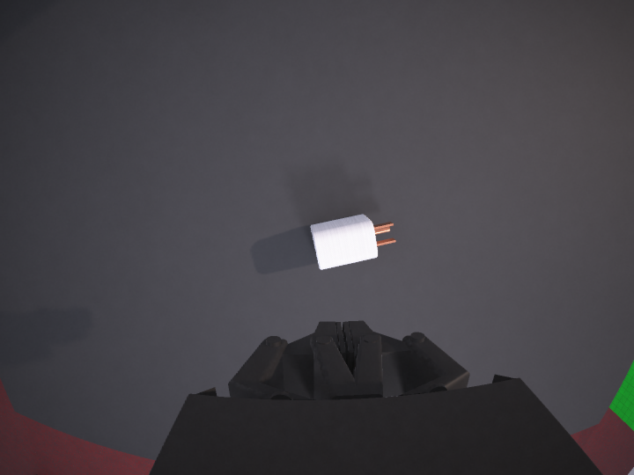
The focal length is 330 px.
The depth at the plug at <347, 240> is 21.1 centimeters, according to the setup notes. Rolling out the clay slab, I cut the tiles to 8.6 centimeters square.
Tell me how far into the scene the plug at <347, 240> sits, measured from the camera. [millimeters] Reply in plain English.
211 millimeters.

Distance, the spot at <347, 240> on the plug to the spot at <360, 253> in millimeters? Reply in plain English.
I get 13 millimeters.

